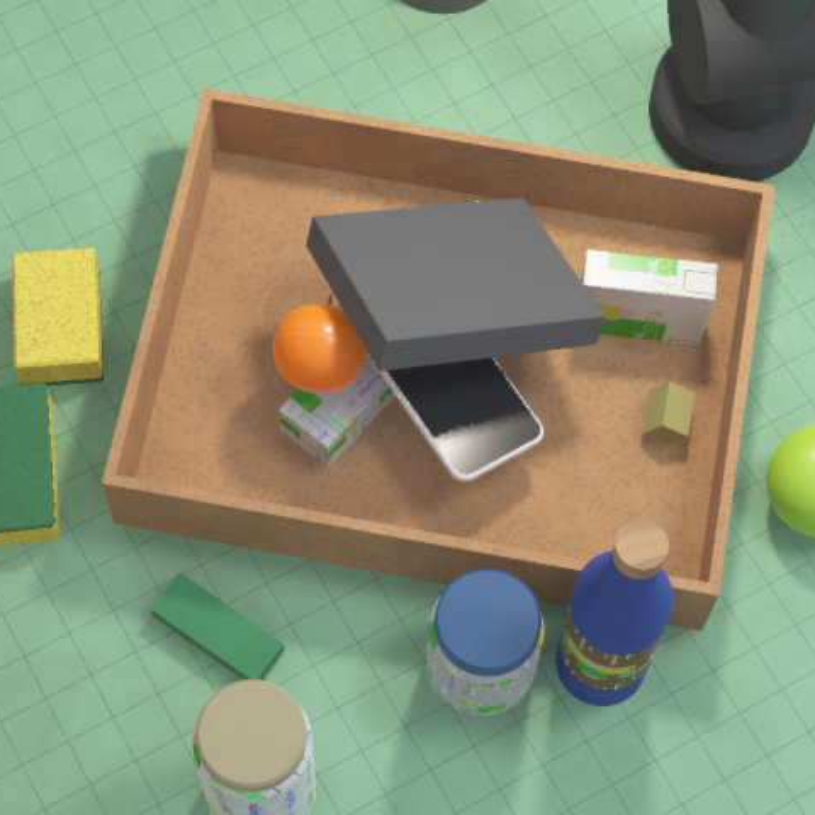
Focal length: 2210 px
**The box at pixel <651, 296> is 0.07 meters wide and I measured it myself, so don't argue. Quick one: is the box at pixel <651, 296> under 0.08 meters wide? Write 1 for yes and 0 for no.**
1

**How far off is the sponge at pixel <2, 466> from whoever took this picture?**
1.24 meters.

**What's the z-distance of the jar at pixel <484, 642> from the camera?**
Depth: 1.15 meters.

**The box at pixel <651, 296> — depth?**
1.25 meters.

